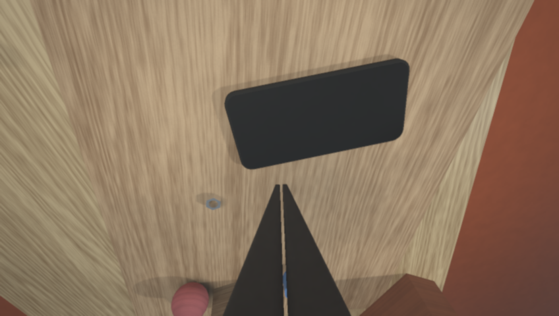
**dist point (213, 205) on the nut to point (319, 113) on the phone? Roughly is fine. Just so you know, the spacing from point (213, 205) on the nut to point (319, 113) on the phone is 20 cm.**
You said it's 20 cm.

